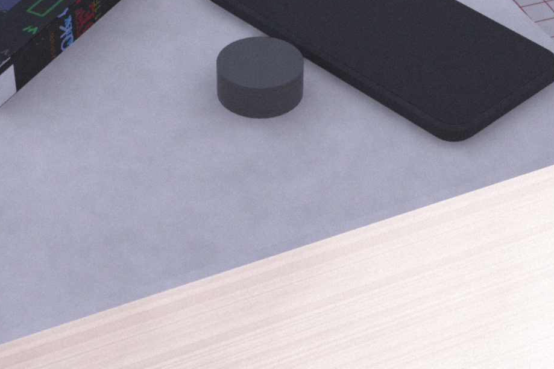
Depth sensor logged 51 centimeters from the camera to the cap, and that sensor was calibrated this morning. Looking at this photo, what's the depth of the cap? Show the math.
Depth ≈ 51.0 cm (given)
No estimate is needed, so the answer is 51.0 cm.
